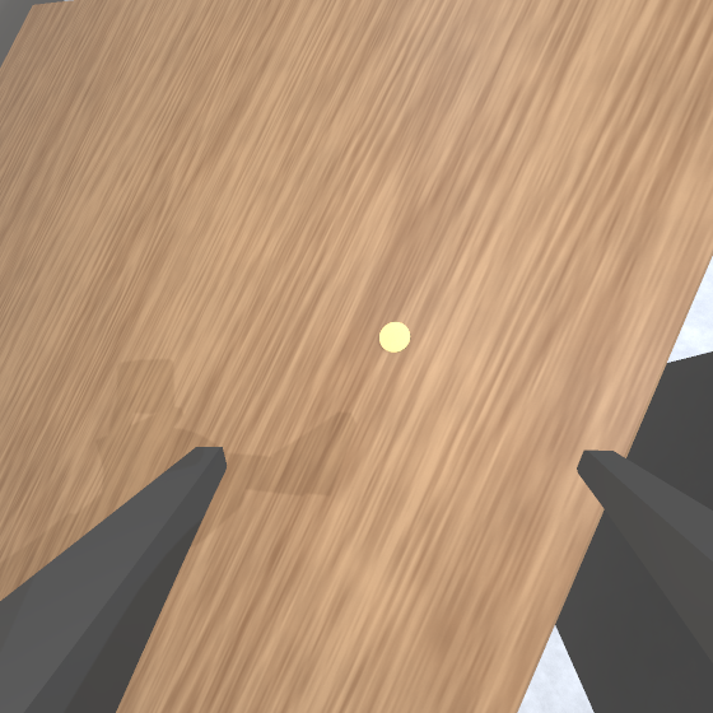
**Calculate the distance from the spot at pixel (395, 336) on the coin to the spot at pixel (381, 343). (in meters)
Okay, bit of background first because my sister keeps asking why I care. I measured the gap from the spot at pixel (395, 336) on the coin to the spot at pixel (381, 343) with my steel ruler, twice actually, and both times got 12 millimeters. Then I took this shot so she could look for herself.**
0.012 m.

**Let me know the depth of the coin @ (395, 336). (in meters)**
~0.235 m.

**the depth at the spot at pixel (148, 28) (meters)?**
~0.445 m.

